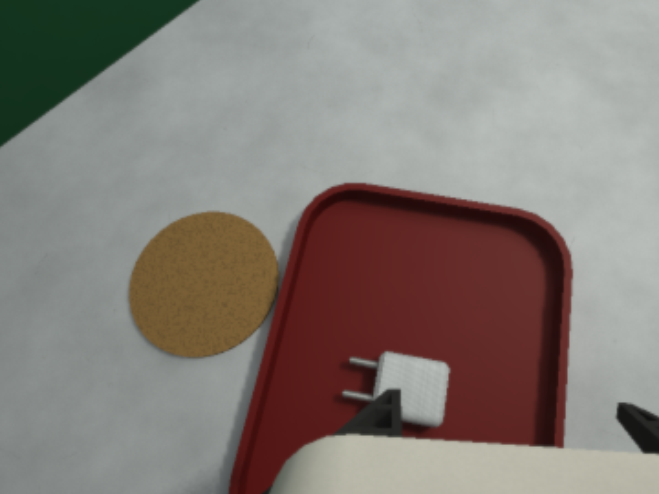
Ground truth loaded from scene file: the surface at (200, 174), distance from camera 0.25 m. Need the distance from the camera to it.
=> The camera is 0.25 m from the surface at (200, 174).
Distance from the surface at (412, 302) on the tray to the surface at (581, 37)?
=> It comes to 0.184 m.
